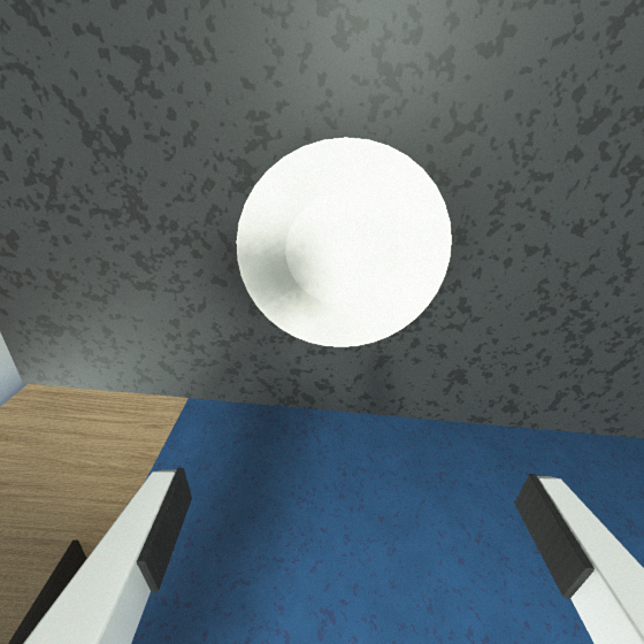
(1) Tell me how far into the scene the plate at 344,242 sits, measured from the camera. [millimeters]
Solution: approx. 231 millimetres
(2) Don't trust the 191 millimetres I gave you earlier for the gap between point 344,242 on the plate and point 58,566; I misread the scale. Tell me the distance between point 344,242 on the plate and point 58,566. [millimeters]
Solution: approx. 2765 millimetres
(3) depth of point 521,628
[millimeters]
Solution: approx. 474 millimetres
